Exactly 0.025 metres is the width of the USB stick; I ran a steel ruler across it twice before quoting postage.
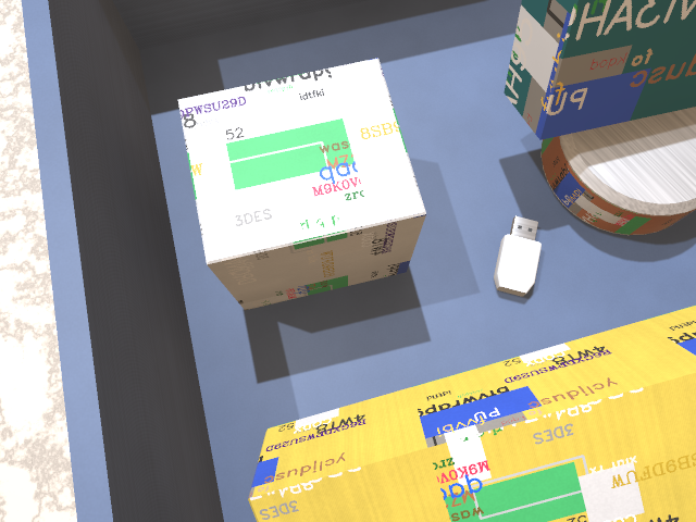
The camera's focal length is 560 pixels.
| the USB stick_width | 0.025 metres |
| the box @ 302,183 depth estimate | 0.271 metres |
